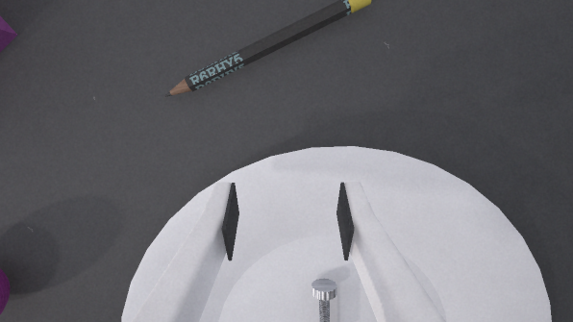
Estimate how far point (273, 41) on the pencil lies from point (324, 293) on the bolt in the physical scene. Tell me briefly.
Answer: roughly 135 mm
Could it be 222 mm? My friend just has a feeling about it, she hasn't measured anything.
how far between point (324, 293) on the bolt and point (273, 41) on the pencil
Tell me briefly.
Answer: Roughly 135 mm in a straight line.
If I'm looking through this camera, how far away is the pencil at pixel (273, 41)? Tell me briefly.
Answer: Estimated at 154 mm.
